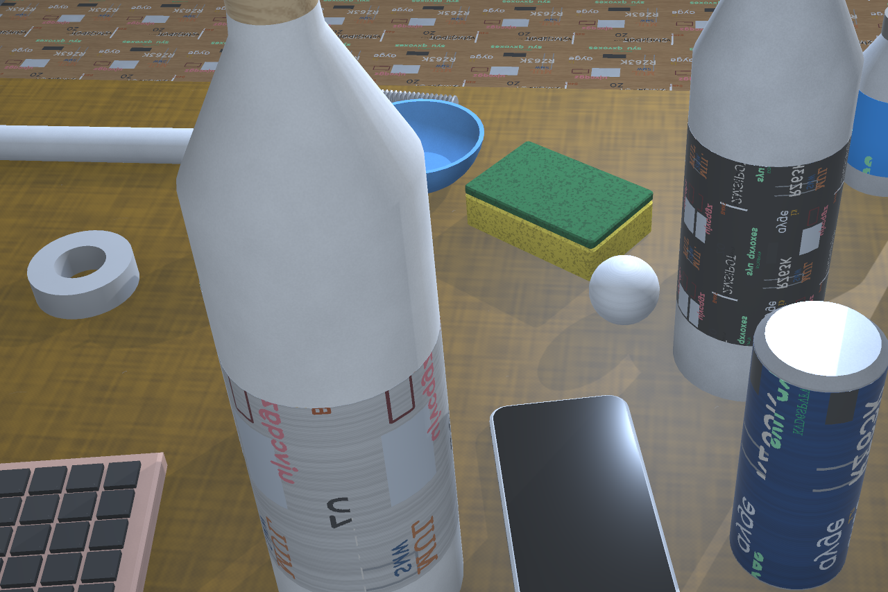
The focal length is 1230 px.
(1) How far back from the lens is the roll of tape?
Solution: 73.7 cm
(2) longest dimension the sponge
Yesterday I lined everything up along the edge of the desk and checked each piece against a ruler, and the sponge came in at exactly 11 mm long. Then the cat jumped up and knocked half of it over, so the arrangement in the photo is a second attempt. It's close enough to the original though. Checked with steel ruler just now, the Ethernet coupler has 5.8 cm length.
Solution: It looks closer to 10.8 cm, so I'd double-check that 11 mm.
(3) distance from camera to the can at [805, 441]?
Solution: 49.5 cm
